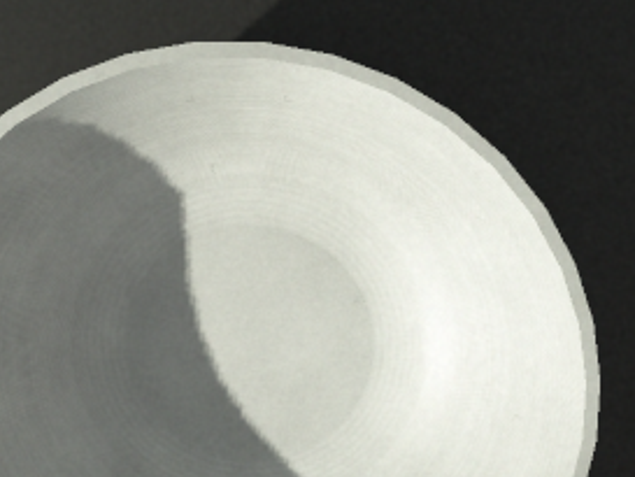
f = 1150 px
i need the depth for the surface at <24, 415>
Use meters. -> About 0.273m
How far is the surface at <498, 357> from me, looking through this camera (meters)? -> About 0.265m
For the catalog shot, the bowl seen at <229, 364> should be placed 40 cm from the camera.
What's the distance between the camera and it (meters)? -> About 0.282m
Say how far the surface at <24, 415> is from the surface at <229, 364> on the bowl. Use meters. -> About 0.05m
